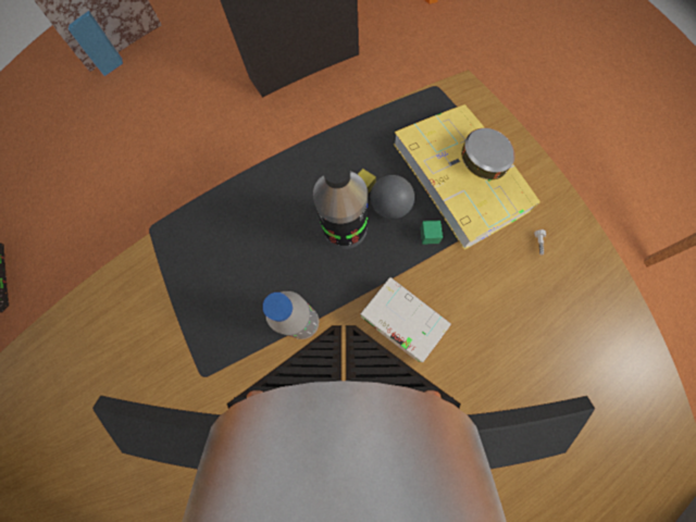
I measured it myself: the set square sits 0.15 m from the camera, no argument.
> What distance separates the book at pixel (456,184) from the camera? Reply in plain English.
It's 0.516 m away.
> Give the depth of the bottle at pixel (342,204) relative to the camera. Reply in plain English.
Approximately 0.404 m.
